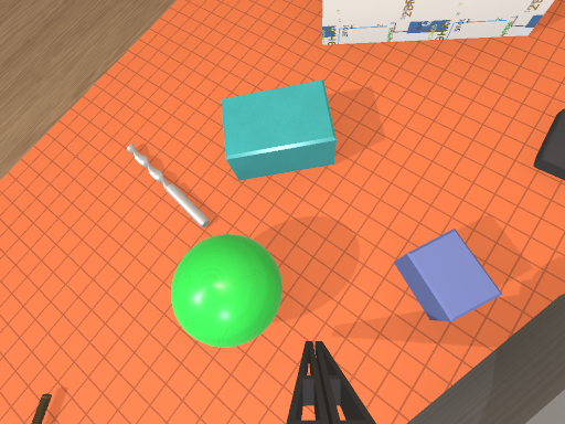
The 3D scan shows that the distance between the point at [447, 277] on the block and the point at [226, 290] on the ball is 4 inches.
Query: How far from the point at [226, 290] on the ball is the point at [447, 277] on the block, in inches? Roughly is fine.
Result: 4 inches.
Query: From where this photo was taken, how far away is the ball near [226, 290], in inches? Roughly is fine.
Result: 5 inches.
